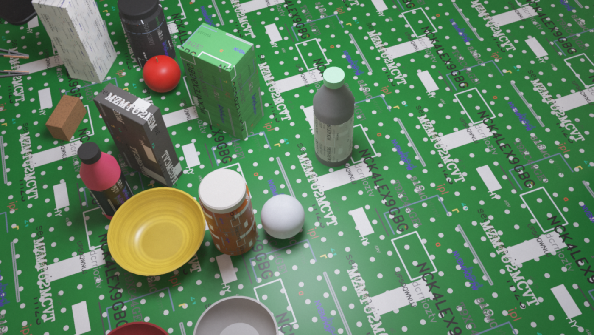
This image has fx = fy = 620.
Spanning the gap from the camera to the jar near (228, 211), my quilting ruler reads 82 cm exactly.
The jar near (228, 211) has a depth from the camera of 82 cm.
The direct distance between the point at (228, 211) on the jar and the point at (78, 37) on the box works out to 44.5 cm.
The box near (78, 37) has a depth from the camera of 103.3 cm.
